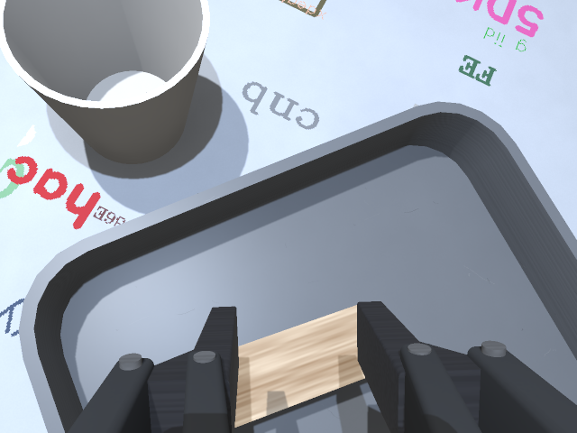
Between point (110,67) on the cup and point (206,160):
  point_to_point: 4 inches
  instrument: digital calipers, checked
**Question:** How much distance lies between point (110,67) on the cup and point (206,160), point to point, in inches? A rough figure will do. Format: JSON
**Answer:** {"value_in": 4}

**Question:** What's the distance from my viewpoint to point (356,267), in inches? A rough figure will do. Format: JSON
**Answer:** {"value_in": 15}

